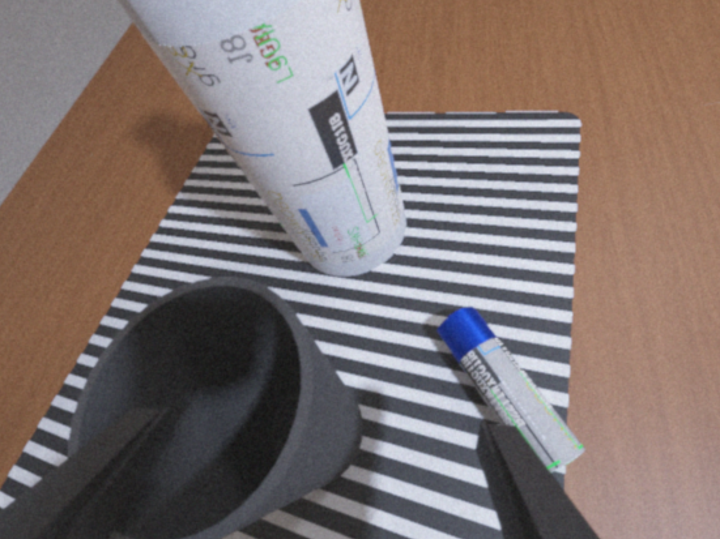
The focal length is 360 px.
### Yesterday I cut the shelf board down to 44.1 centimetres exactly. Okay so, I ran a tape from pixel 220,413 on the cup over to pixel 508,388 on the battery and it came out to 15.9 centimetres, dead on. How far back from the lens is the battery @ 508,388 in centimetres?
Roughly 18.9 centimetres.

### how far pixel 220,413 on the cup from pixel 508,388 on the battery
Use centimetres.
15.9 centimetres.

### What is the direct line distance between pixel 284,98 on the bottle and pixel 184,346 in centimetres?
Roughly 12 centimetres.

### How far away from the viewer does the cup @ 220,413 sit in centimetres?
Roughly 19.4 centimetres.

